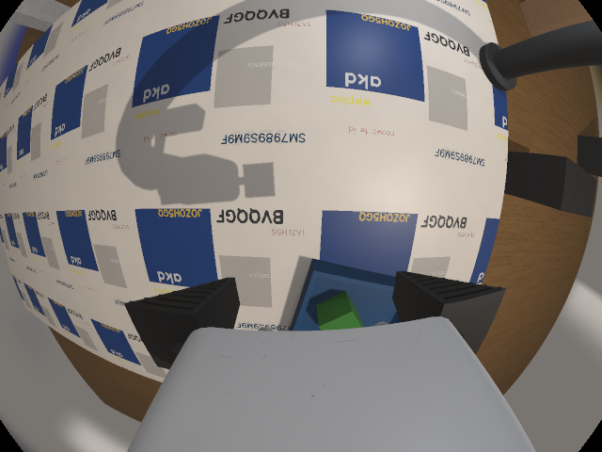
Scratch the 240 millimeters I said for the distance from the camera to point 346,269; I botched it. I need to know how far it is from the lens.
around 298 millimeters
